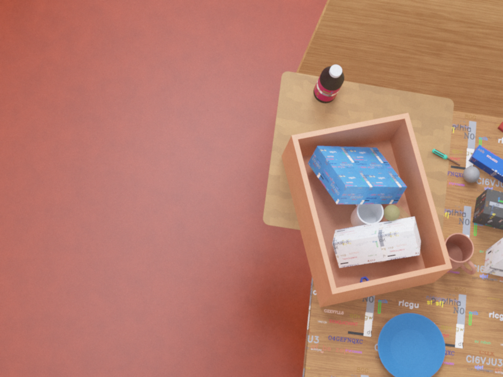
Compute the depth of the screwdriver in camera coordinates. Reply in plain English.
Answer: Its depth is about 331 cm.
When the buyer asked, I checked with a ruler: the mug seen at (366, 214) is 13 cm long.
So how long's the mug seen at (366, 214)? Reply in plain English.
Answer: No need to estimate: it's 13 cm.
